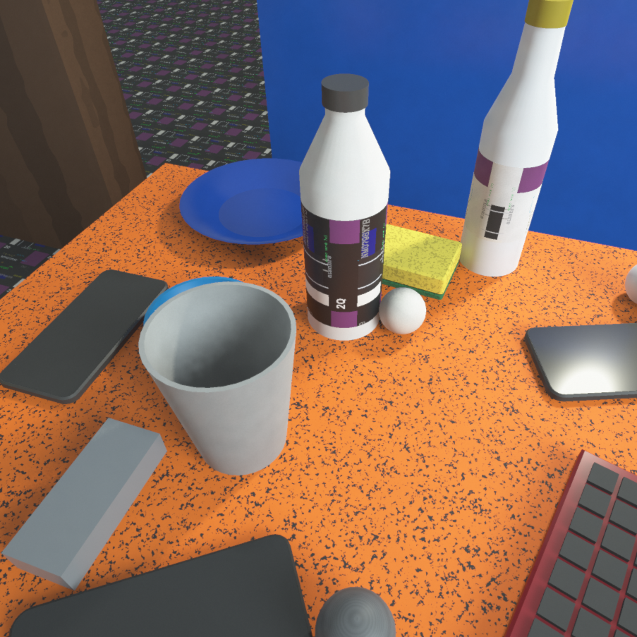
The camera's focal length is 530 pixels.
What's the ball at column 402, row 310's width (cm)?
3.8 centimetres

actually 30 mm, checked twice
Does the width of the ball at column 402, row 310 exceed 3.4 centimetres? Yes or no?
no

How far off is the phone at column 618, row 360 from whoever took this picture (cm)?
34 centimetres

